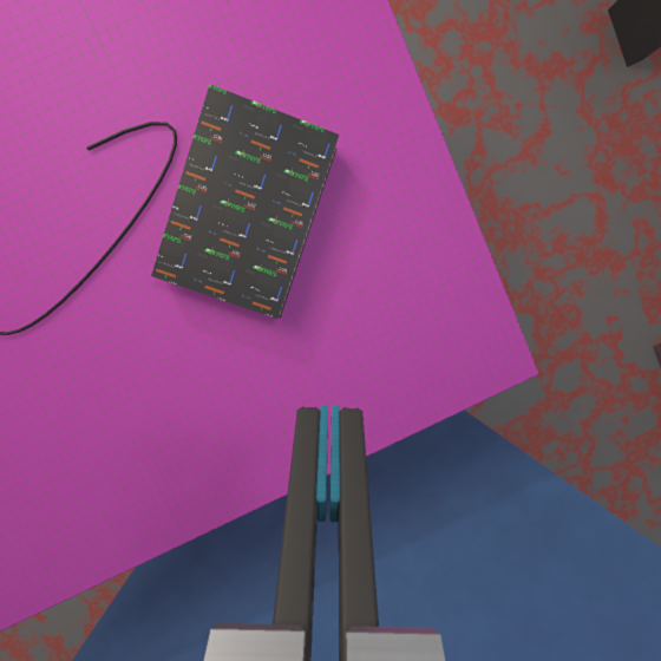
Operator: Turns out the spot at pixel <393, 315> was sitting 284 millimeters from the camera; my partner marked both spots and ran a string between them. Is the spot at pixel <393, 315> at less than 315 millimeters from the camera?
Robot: yes
